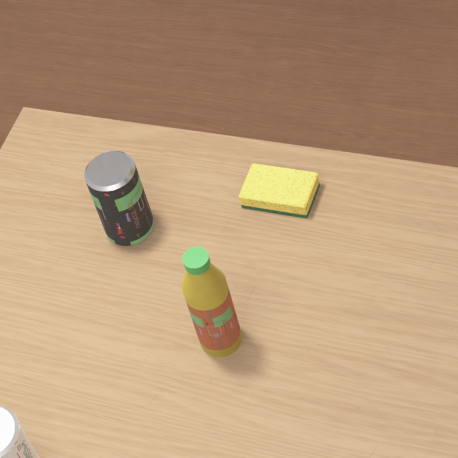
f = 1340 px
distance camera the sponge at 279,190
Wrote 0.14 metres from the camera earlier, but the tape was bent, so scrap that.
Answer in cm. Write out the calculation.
Actual size: about 6.2 cm
Edges: (275, 213), (283, 168)
Size in pixels = sqrt((283 - 275)^2 + (213 - 168)^2) = 46 px
Depth = focal length * actual size / size in pixels = 1340 * 6.2 / 46 = 180.6 cm
